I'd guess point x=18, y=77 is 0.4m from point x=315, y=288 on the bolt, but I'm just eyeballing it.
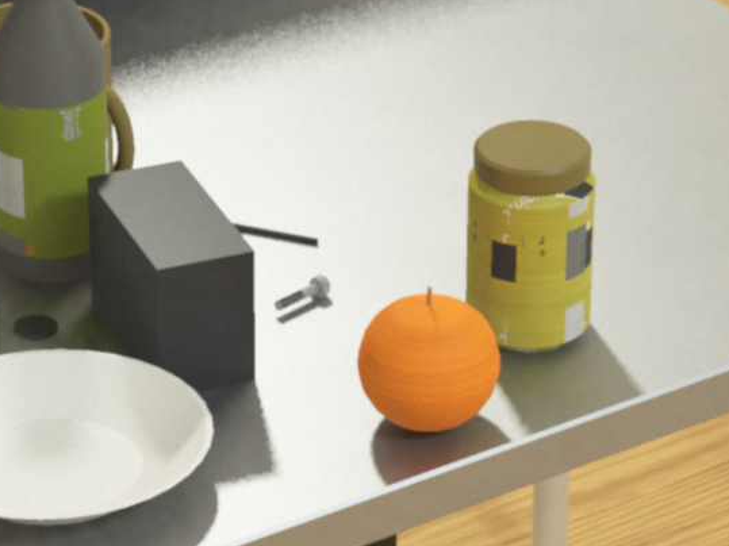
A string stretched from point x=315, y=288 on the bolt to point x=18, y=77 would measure 0.19m.
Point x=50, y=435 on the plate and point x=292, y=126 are 0.37m apart.
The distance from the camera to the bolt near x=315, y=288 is 2.11m.
